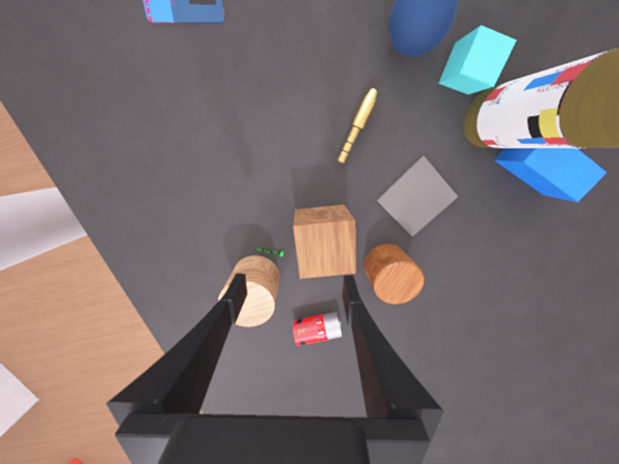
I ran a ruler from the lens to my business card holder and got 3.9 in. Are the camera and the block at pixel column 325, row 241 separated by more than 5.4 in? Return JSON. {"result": true}
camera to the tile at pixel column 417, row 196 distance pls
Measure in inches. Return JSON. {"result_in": 8.1}
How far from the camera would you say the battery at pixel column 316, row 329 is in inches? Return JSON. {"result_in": 9.2}
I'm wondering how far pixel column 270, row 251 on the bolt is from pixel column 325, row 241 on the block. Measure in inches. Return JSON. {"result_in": 2.9}
